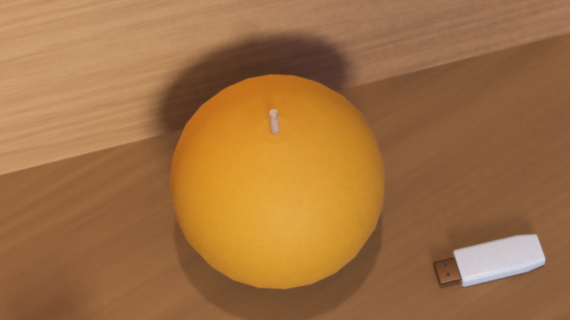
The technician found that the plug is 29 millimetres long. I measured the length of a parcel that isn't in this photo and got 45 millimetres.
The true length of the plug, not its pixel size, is 29 millimetres.
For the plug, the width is 10 millimetres.
